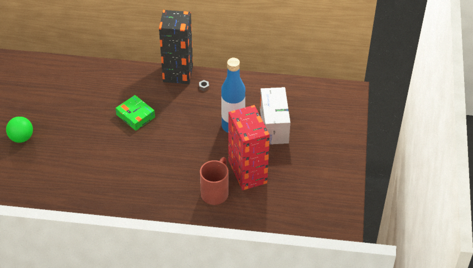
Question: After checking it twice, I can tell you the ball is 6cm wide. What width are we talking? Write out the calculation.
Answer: Physical size ≈ 6.0 cm (from the question)
There's nothing to calculate: the width is 6.0 cm.
